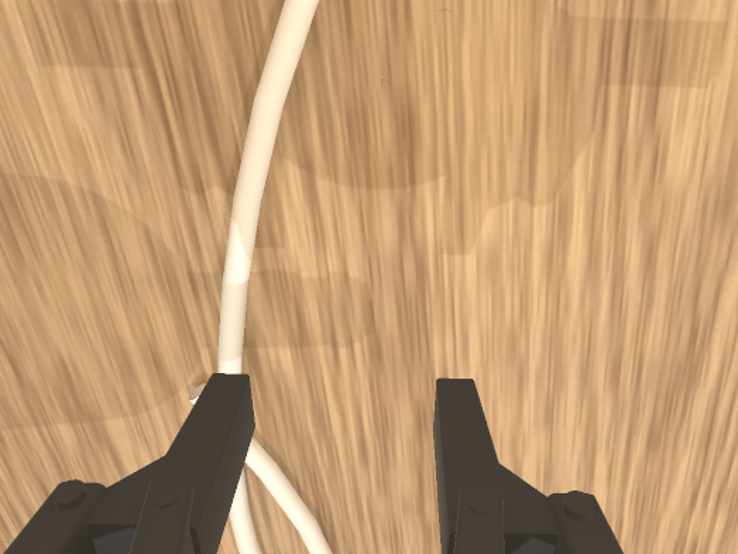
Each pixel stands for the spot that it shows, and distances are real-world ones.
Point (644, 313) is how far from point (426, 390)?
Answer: The Euclidean distance from point (426, 390) to point (644, 313) measures 2.5 in.
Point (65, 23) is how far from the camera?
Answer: Point (65, 23) sits 5.2 in from the camera.
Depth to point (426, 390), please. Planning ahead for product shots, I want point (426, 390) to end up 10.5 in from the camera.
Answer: Along the camera's viewing axis, point (426, 390) is 6.9 in out.
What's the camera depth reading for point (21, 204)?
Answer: Point (21, 204) has a depth from the camera of 6.1 in.
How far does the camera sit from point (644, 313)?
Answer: Measured from the camera, point (644, 313) is 6.2 in away.
